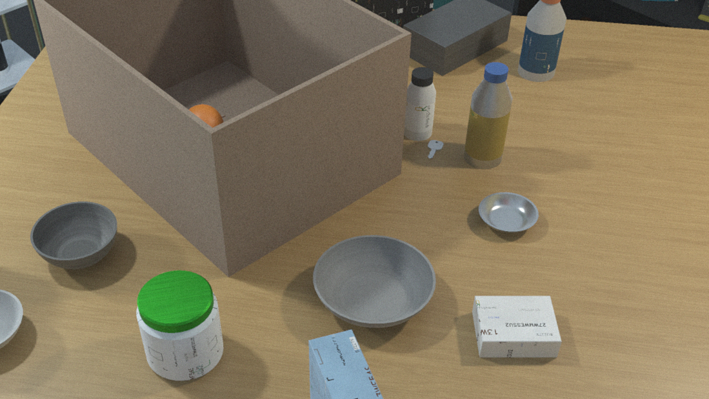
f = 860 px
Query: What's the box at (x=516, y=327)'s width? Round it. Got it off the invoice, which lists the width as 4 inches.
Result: The stated value is 4 inches.
